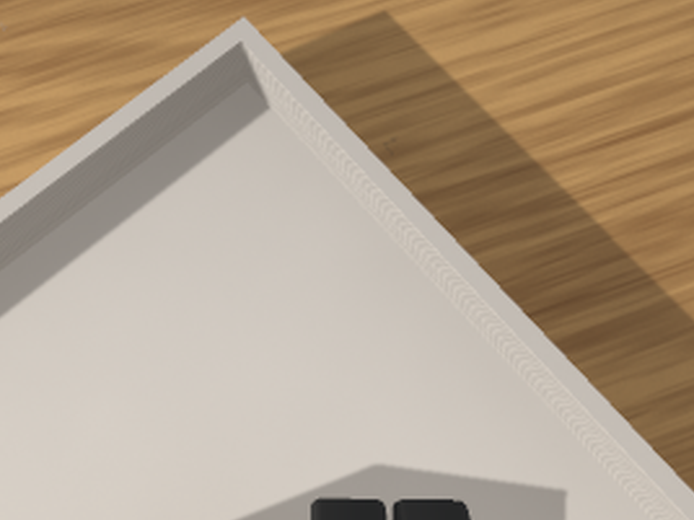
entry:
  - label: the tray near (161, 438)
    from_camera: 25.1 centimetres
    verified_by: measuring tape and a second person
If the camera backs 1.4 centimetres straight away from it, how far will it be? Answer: 26.5 centimetres.
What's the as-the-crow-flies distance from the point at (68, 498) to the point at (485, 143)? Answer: 14.3 centimetres.
